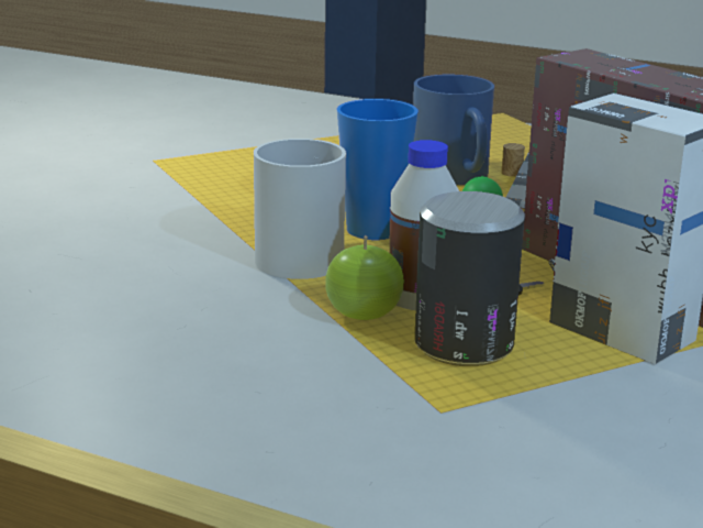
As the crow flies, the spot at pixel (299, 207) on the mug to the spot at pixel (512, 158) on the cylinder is 13.7 in.
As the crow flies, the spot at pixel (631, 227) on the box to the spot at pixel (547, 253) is 7.6 in.
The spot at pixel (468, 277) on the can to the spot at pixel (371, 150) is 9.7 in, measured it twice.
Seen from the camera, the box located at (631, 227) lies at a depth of 33.8 in.
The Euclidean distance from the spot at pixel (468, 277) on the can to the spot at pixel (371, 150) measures 9.7 in.
